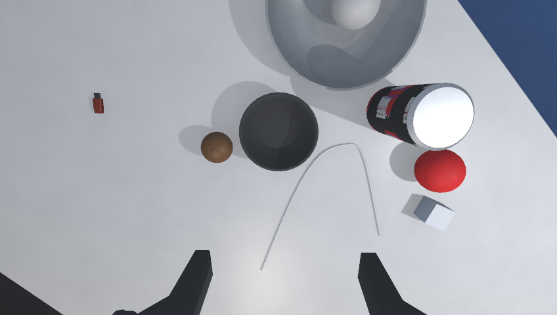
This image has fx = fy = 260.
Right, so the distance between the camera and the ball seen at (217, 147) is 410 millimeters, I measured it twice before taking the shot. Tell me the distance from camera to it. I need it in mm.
410 millimeters

